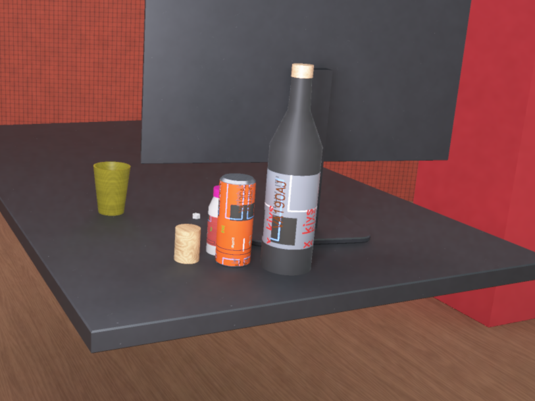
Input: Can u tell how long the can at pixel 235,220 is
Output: 0.14 m
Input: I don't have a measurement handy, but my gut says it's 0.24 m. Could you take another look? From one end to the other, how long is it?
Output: 0.14 m
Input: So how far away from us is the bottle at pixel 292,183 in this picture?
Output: 1.01 m
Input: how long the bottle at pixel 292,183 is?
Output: 0.3 m
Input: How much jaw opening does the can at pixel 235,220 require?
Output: 0.05 m
